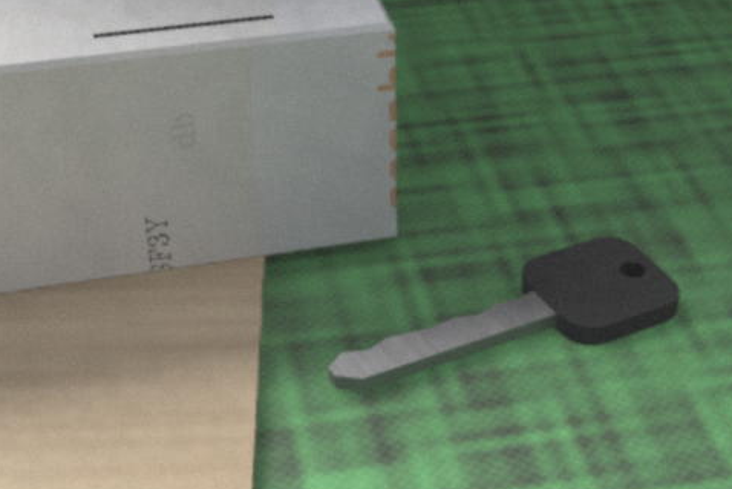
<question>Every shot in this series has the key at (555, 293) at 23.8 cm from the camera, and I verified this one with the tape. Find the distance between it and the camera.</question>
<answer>23.8 cm</answer>
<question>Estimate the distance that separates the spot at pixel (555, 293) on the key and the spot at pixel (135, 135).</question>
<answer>6.2 cm</answer>
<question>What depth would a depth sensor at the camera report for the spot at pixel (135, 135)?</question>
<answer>23.1 cm</answer>
